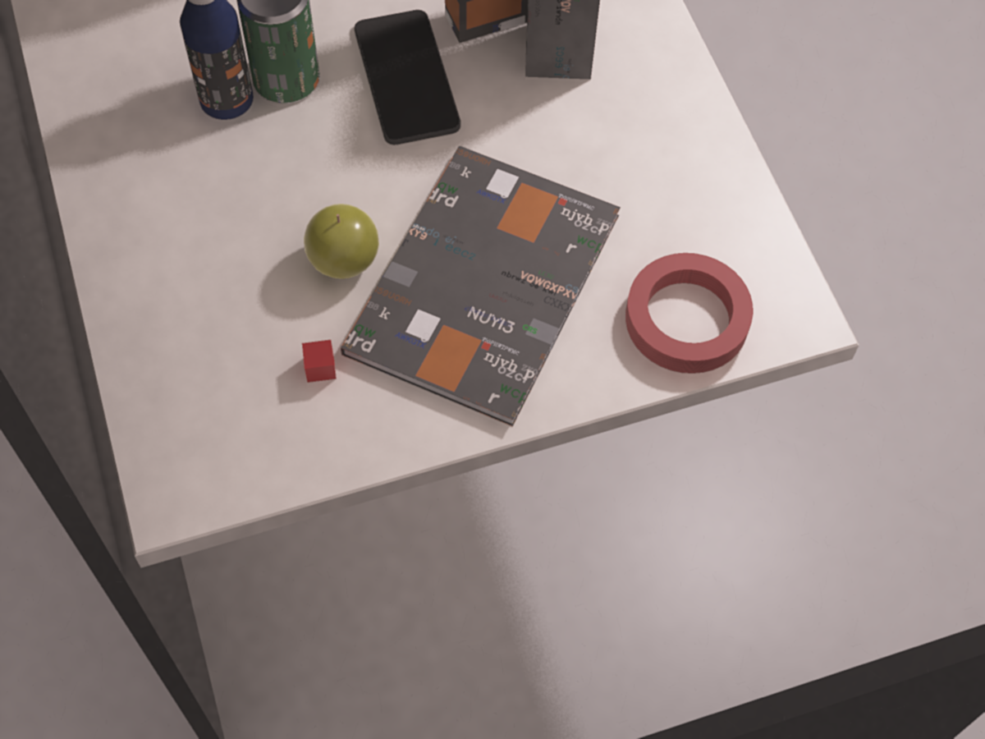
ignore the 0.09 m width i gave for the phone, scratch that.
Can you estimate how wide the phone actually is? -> roughly 0.08 m
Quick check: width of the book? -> I'd put it at 0.17 m.
